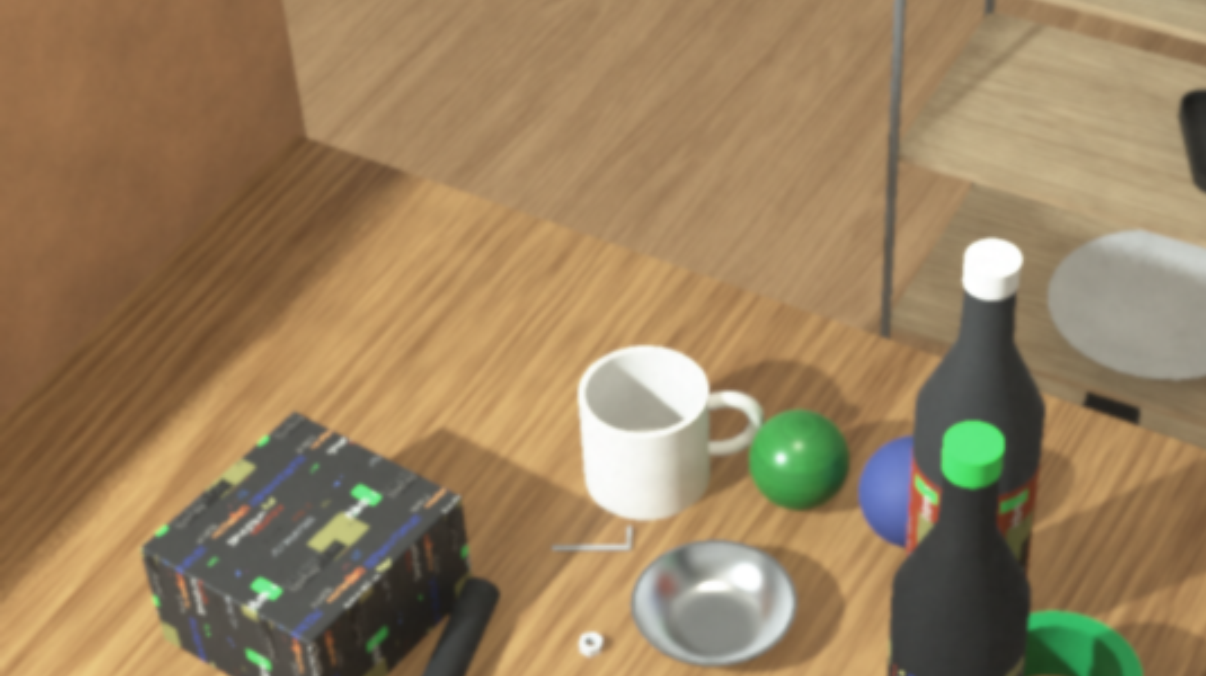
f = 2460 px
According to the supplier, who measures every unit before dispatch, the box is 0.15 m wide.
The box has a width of 0.15 m.
